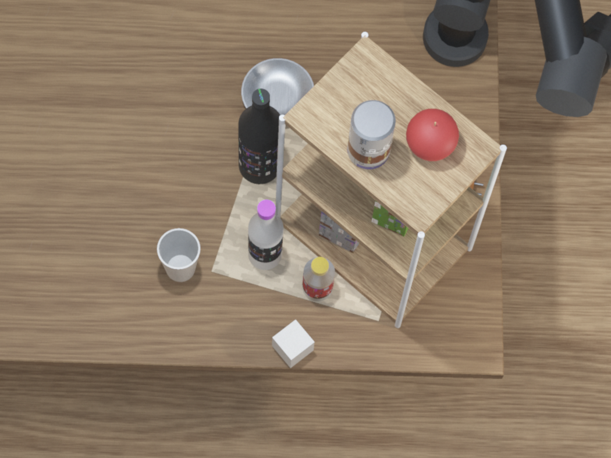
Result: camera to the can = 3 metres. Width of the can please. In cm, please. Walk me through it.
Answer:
Depth ≈ 300.0 cm, as given
Edges: (349, 131), (392, 138)
Apparent size = sqrt((392 - 349)^2 + (138 - 131)^2) = 44 px
Focal length ≈ 1890 px
Real size = depth * apparent size / focal length = 300.0 * 44 / 1890 = 7.0 cm
